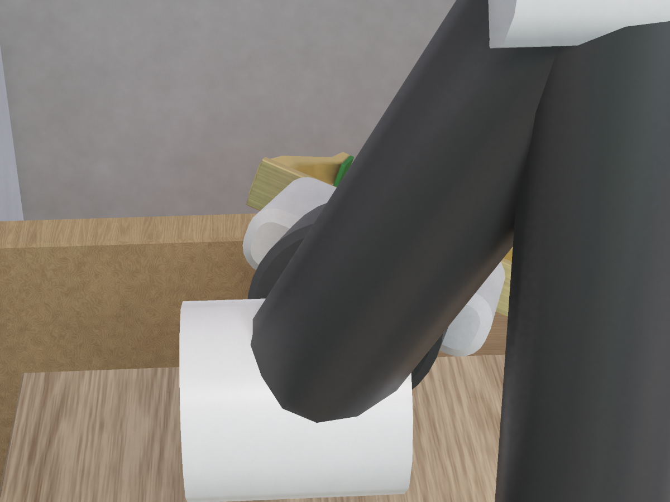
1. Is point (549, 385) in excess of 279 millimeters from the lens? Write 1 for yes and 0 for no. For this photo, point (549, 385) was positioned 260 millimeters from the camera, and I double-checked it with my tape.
0
